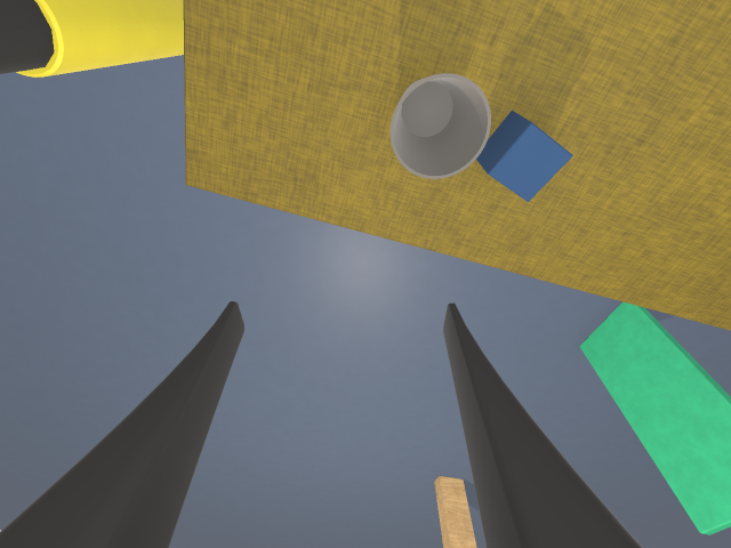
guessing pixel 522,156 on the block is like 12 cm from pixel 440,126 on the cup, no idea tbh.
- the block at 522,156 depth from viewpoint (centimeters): 35
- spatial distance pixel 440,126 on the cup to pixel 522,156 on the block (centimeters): 9.6
